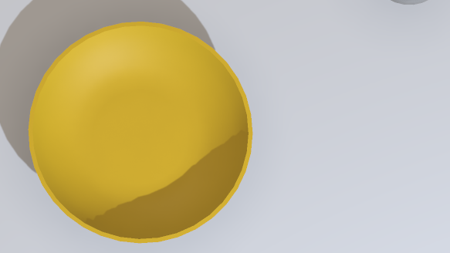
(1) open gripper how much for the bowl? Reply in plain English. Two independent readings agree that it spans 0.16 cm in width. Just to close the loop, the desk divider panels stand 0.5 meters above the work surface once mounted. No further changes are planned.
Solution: 0.16 cm can't be right. It looks like about 0.16 meters.
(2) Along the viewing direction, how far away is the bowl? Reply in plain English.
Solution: Somewhere near 2.12 meters.
